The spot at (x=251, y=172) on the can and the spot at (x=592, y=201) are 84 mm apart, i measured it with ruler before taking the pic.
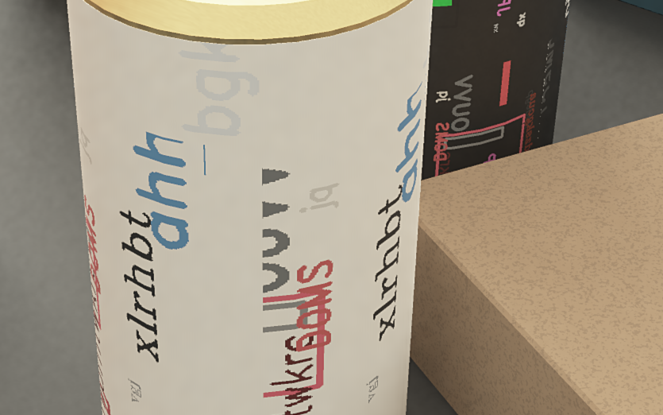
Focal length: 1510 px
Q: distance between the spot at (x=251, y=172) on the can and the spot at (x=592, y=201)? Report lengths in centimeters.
8.4 cm.
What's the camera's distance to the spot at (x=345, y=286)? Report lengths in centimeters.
20.5 cm.
